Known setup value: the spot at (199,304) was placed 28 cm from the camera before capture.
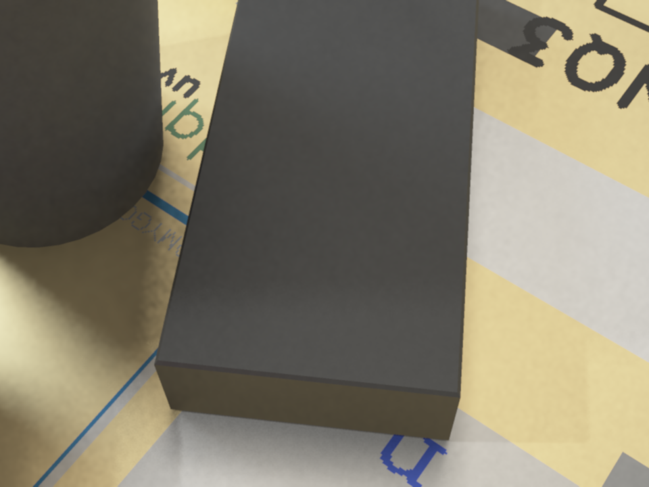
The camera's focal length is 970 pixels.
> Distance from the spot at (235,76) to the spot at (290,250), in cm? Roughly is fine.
Taking depth into account, the spot at (290,250) and the spot at (235,76) are 7 cm apart.
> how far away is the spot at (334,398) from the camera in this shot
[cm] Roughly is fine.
Along the camera's viewing axis, the spot at (334,398) is 28 cm out.
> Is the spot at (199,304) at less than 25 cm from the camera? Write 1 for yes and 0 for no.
0
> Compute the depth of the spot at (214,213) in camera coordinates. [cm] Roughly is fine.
The depth at the spot at (214,213) is 30 cm.
